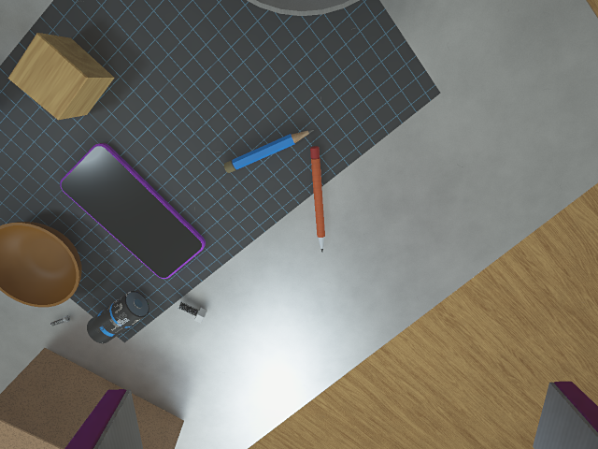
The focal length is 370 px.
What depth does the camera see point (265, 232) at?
Roughly 40 centimetres.

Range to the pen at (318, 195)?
I'd say 37 centimetres.

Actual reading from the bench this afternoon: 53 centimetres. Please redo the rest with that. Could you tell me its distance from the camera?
I'll go with the given 53 centimetres.

